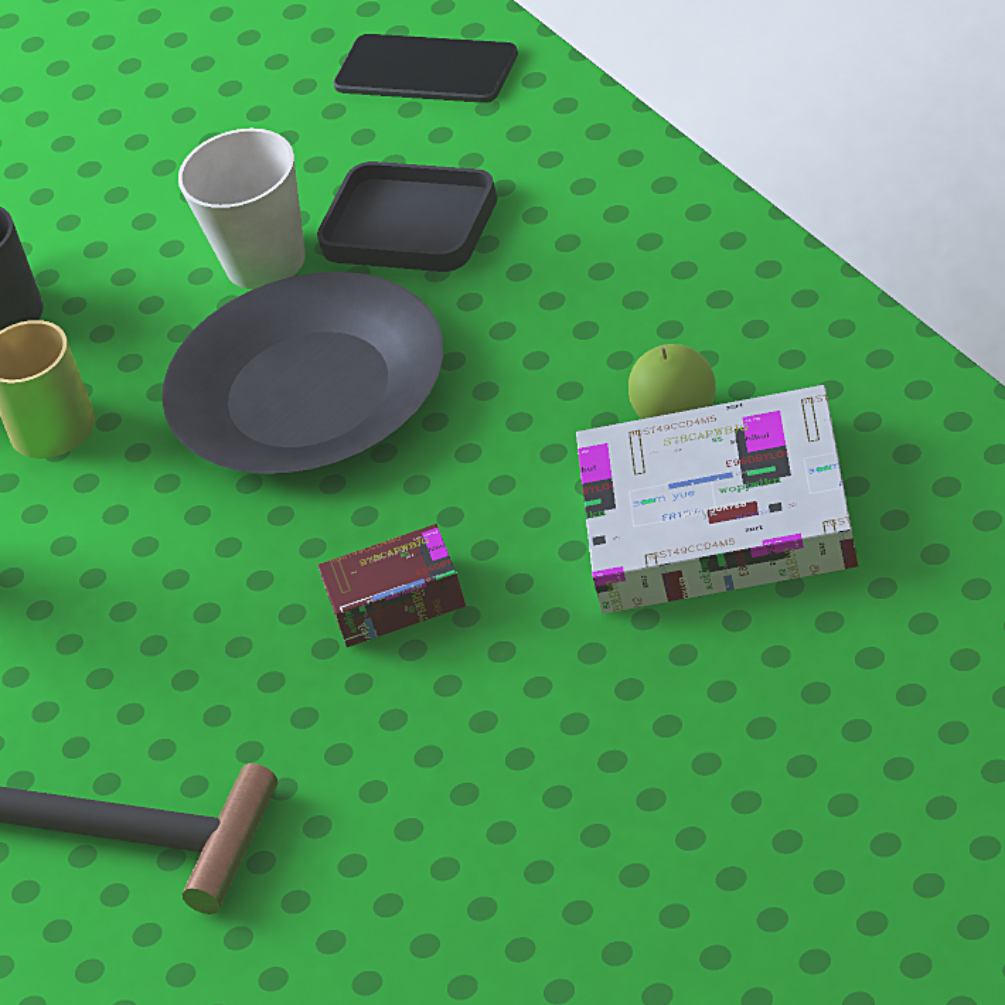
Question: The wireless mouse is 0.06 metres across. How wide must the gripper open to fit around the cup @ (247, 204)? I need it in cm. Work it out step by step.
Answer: Depth ≈ 307.4 cm
Opposite edges: (199, 224), (297, 191)
Span in pixels = √((297 - 199)² + (224 - 191)²) = 103 px
Focal length ≈ 4050 px
Physical span = depth · span in pixels / focal length = 307.4 · 103 / 4050 = 7.8 cm
